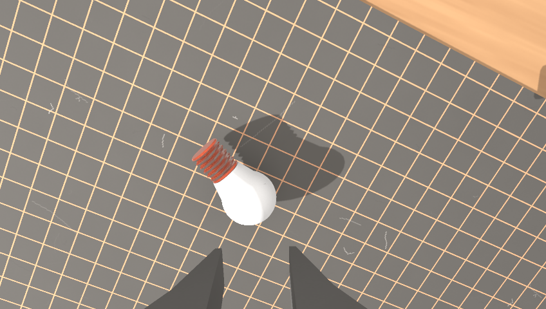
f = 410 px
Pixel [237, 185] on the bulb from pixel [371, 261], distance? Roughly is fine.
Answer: approximately 10 centimetres
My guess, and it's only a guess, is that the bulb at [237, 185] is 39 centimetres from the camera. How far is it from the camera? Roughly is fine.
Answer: approximately 20 centimetres
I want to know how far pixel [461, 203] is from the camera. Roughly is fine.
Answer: approximately 24 centimetres
